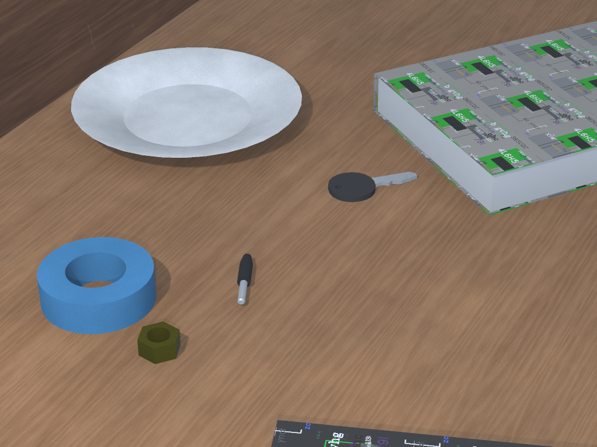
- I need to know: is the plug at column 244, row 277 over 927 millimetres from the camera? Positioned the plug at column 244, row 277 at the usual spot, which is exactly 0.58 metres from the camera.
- no
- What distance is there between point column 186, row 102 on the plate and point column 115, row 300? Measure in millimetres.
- The distance from point column 186, row 102 on the plate to point column 115, row 300 is 187 millimetres.
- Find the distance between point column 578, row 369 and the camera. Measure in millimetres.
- The distance between the lens and point column 578, row 369 is 537 millimetres.
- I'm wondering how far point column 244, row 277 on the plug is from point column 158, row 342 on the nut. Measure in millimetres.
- A string stretched from point column 158, row 342 on the nut to point column 244, row 277 on the plug would measure 57 millimetres.
